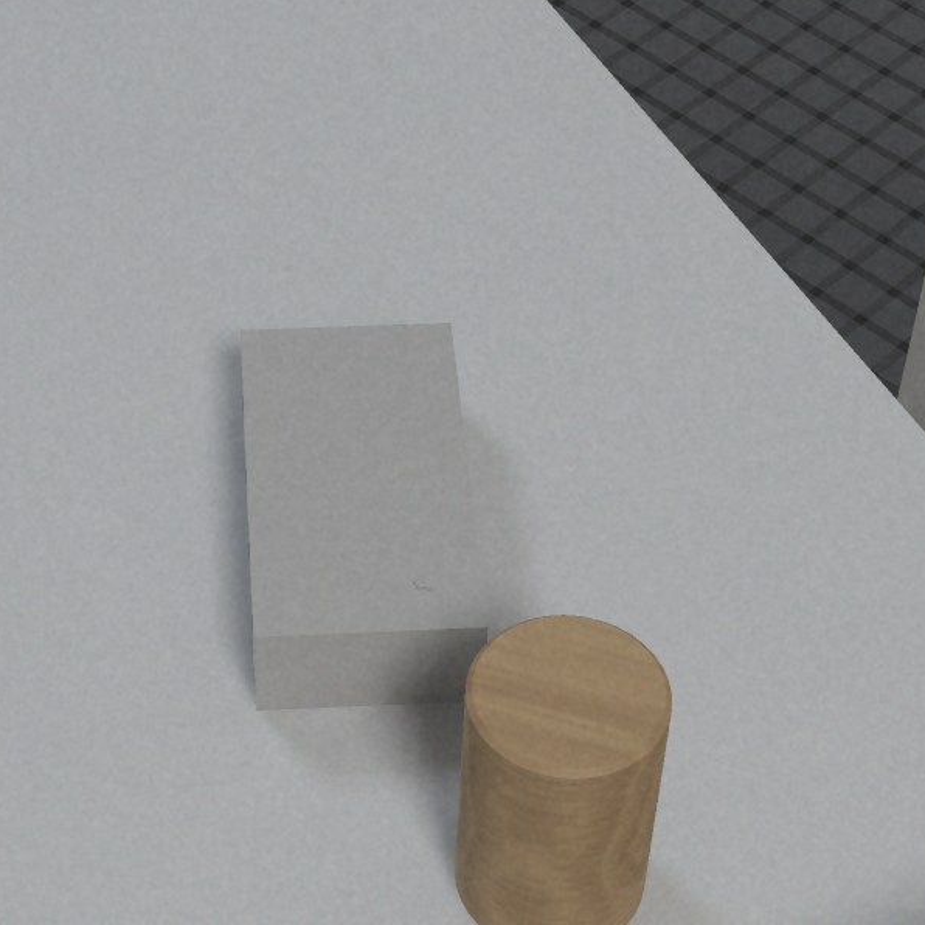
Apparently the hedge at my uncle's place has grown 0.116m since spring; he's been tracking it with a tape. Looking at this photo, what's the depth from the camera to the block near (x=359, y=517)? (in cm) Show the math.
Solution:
Actual size: about 3.0 cm
Edges: (249, 520), (472, 510)
Size in pixels = sqrt((472 - 249)^2 + (520 - 510)^2) = 223 px
Focal length: about 2620 px
Distance from the camera = focal length * actual size / size in pixels = 2620 * 3.0 / 223 = 35.2 cm
